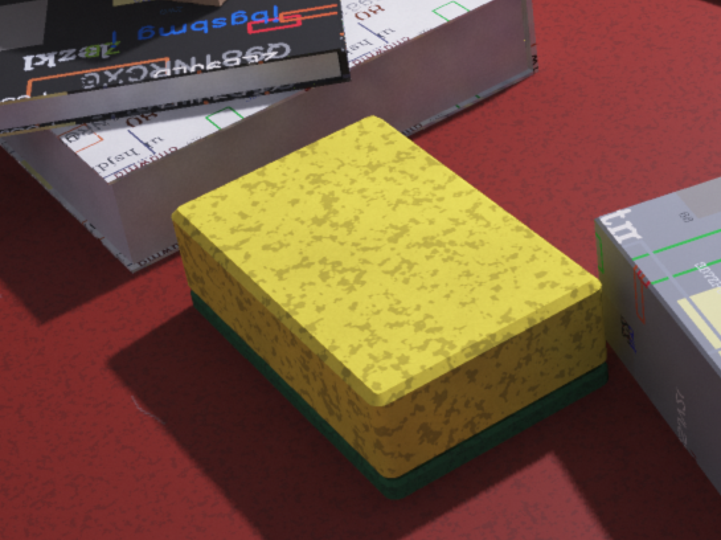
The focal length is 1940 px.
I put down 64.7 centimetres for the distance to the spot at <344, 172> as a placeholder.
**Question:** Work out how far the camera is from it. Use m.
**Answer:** 0.495 meters

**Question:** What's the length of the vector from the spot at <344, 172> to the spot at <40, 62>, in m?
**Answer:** 0.103 meters

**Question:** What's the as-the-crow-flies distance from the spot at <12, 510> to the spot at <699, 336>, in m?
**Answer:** 0.167 meters

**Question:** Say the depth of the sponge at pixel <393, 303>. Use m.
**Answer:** 0.45 meters

